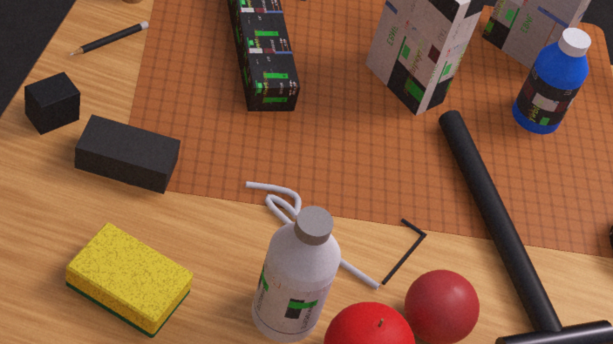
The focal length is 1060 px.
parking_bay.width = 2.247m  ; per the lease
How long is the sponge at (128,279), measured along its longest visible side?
0.098m
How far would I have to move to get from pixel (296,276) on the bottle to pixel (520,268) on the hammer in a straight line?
0.256m
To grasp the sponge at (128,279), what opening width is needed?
0.066m
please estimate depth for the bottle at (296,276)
0.853m
